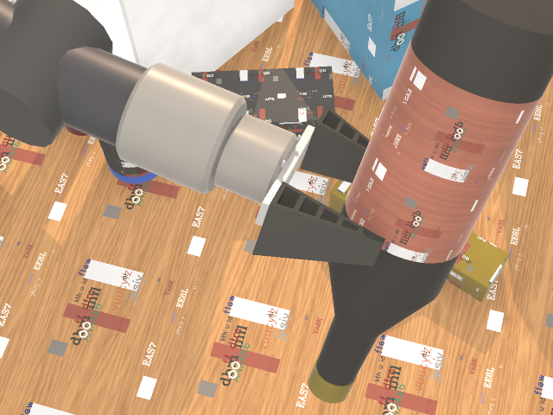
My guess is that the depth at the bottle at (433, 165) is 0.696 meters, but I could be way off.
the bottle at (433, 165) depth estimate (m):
0.496
